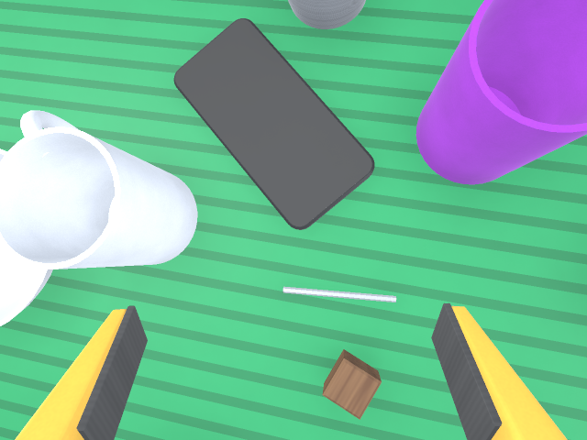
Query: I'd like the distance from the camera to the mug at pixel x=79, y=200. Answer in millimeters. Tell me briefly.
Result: Estimated at 254 millimeters.
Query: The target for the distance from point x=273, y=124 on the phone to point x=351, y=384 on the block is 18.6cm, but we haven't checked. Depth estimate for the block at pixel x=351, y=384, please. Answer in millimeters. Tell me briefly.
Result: Depth: 234 millimeters.
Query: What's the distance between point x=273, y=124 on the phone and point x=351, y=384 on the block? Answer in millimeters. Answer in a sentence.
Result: The distance is about 180 millimeters.
